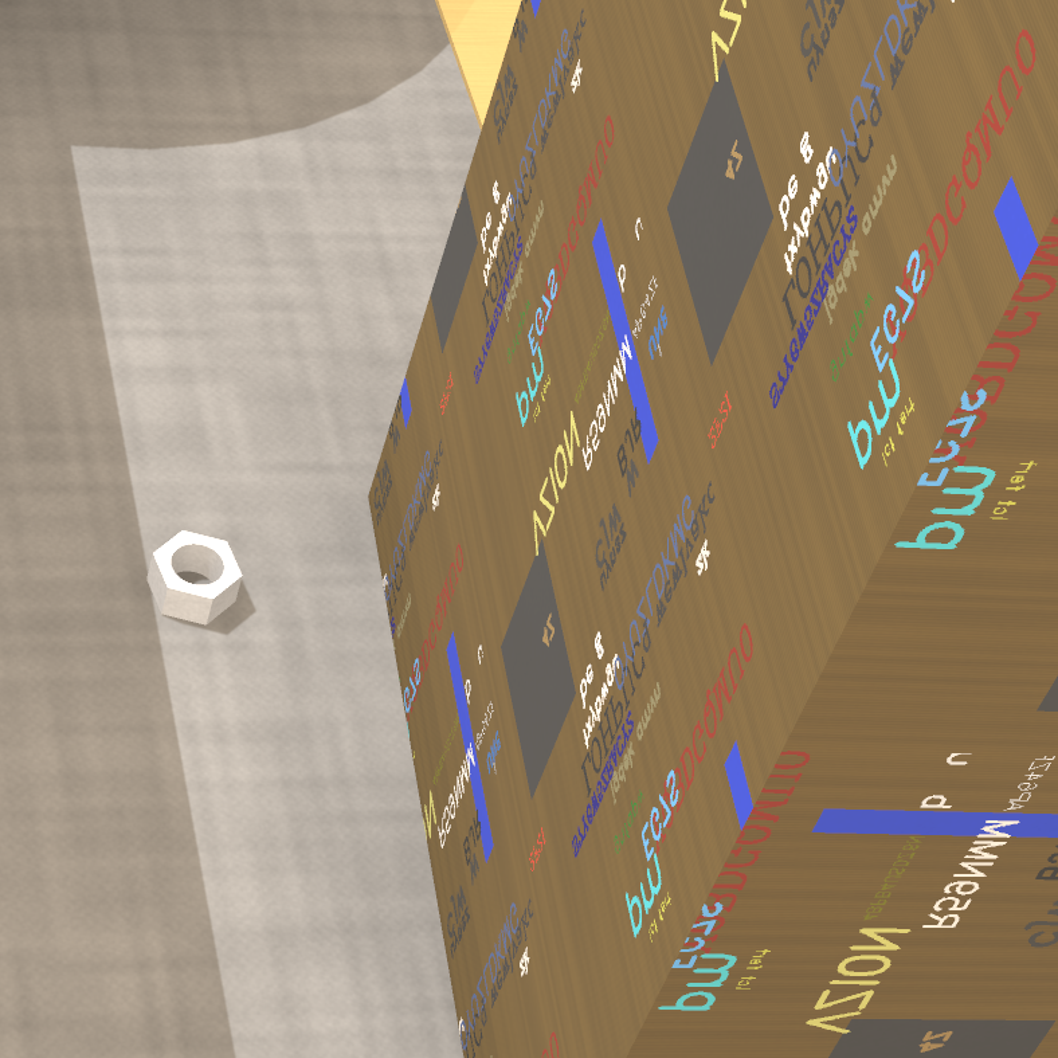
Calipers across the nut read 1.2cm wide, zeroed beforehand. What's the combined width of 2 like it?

2.4cm

